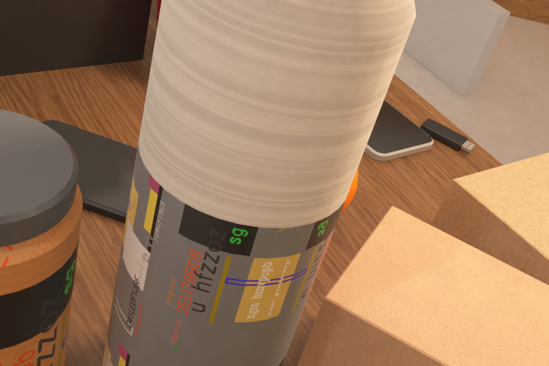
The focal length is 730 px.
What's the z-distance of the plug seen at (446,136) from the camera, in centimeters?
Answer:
66.8 centimeters
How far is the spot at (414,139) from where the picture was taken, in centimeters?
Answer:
64.9 centimeters
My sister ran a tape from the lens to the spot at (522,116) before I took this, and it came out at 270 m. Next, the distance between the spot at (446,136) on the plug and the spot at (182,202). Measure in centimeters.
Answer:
44.9 centimeters
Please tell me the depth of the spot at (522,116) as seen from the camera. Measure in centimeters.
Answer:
It looks closer to 273.2 centimeters, so I'd double-check that 270 m.
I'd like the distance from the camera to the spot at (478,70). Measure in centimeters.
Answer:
268.7 centimeters
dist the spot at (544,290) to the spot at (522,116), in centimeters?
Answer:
249.5 centimeters
